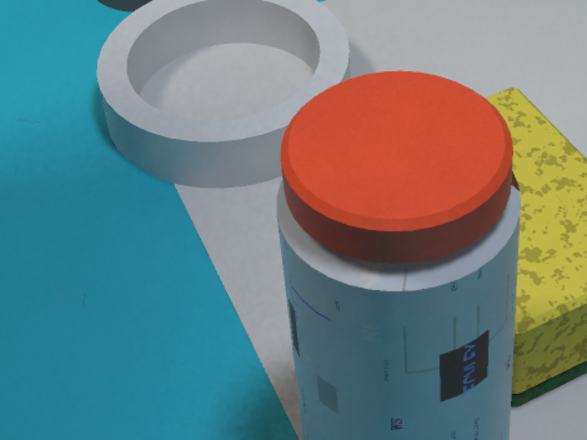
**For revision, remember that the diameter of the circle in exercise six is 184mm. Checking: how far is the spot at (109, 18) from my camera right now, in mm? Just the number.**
618

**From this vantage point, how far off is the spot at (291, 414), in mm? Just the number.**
463

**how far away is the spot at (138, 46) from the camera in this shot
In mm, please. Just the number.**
570

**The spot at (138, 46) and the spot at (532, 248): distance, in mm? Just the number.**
199

